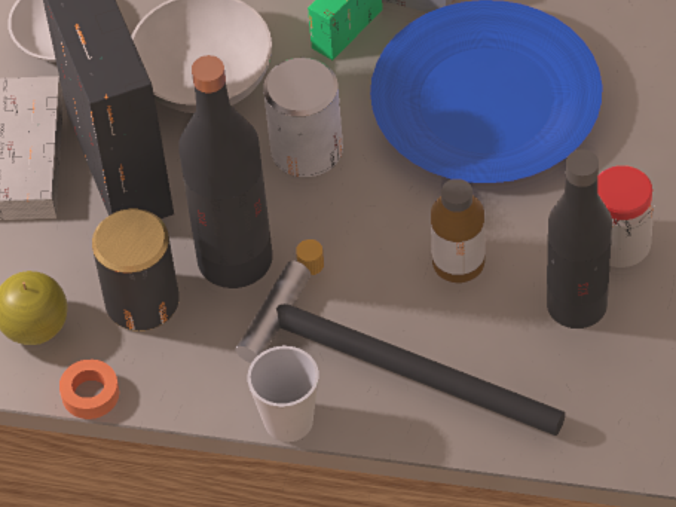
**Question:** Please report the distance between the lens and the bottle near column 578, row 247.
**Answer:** approximately 2.58 m

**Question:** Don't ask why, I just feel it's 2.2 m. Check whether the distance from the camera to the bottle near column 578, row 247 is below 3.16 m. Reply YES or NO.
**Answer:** YES

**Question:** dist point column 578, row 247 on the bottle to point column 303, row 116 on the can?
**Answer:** approximately 0.32 m

